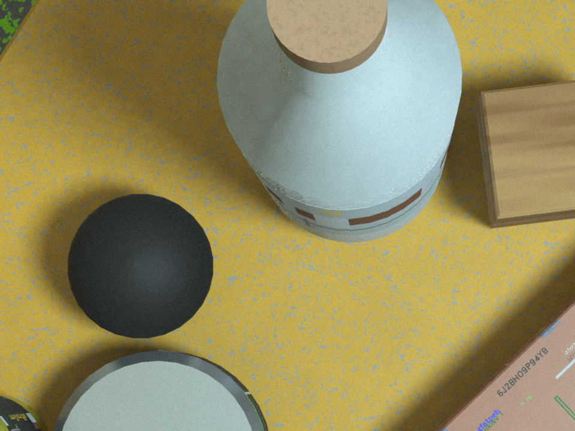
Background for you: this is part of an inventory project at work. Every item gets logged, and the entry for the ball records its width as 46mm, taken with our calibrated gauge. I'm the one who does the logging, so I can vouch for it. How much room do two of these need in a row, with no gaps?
It works out to 92mm.
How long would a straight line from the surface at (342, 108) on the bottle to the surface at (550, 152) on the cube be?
Taking depth into account, the surface at (342, 108) on the bottle and the surface at (550, 152) on the cube are 166mm apart.
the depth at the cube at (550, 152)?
The z-distance from the camera to the cube at (550, 152) is 588mm.
